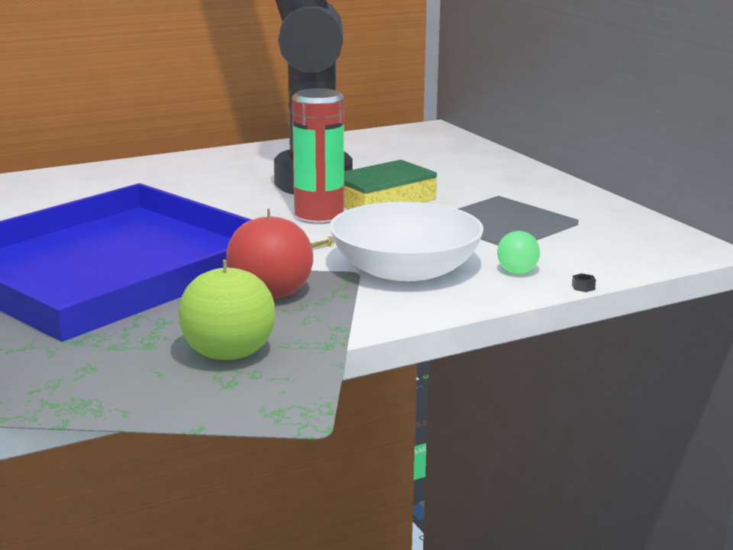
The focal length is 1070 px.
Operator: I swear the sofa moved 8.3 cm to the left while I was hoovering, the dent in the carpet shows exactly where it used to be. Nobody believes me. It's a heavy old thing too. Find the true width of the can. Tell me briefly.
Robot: 5.1 cm, roughly.
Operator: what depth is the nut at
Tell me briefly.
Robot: Roughly 95.5 cm.
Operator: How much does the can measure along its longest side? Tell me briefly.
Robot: I'd say 13.8 cm.
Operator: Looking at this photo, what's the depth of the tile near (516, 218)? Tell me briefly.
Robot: Around 112.3 cm.
